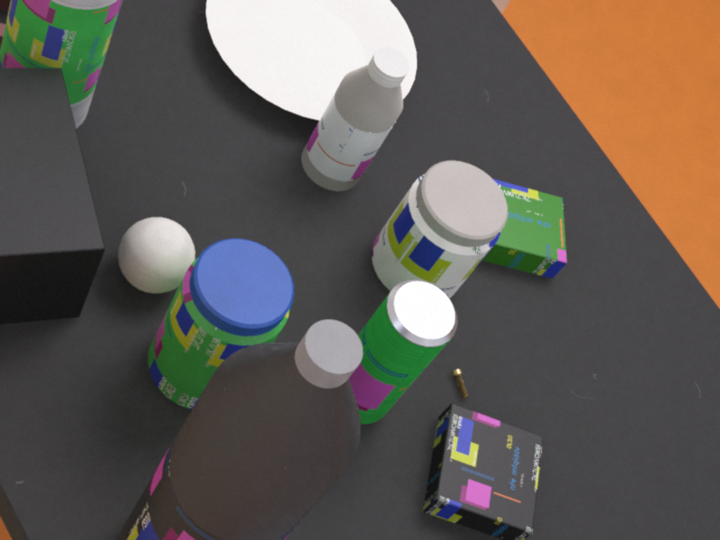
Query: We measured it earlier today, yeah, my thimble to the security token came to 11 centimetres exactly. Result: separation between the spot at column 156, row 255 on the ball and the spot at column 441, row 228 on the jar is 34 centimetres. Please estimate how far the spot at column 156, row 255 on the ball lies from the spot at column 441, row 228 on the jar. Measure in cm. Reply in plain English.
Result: Straight-line distance, the spot at column 156, row 255 on the ball to the spot at column 441, row 228 on the jar: 34 centimetres.
